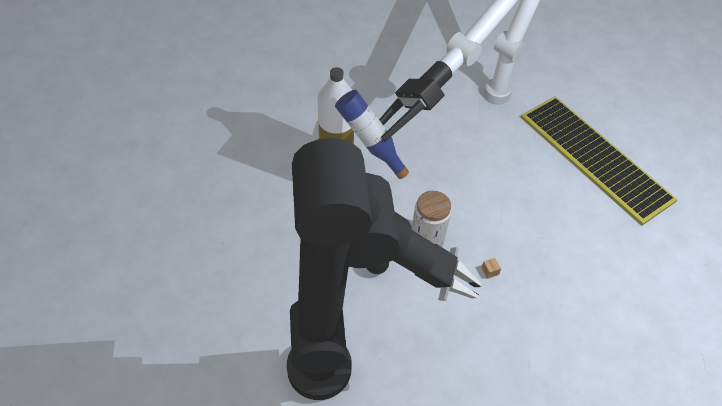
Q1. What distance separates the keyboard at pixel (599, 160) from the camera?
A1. The distance from the camera to the keyboard at pixel (599, 160) is 179.3cm.

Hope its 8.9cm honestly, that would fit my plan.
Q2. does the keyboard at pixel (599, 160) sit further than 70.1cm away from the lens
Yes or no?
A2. Yes.

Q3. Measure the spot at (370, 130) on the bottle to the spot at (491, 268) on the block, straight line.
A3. Measured point to point, the spot at (370, 130) on the bottle and the spot at (491, 268) on the block are 41.9cm apart.

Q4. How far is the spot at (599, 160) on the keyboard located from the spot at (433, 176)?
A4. Measured in 3D, the distance from the spot at (599, 160) on the keyboard to the spot at (433, 176) is 44cm.

